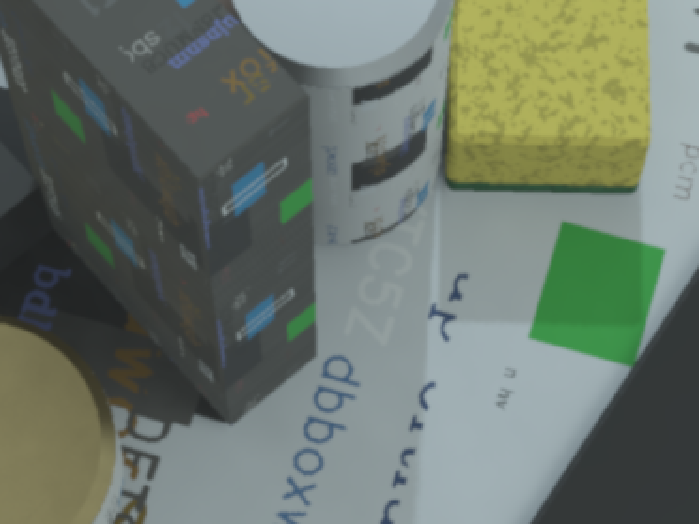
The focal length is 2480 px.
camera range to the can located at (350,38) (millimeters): 670
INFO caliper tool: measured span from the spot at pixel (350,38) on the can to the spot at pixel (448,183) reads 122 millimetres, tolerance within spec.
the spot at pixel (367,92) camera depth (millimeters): 674
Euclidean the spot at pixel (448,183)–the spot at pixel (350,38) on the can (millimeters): 122
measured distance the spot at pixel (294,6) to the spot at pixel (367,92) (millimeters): 31
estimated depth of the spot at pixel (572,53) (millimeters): 759
